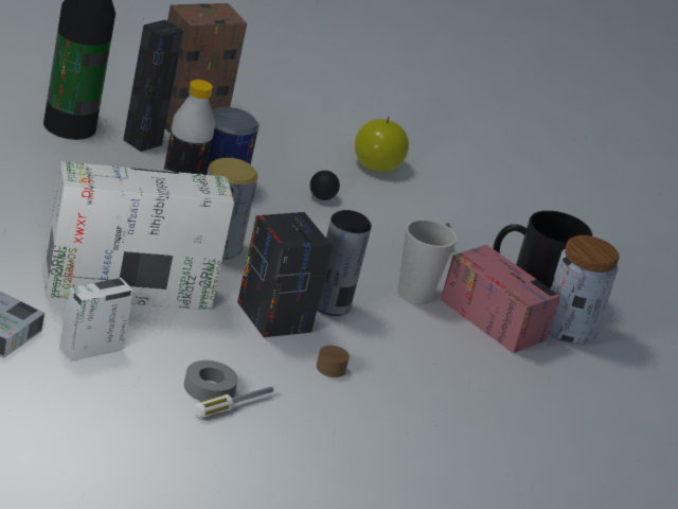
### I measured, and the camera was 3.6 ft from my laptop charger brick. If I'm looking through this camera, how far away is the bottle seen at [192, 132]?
That's 9.2 ft.

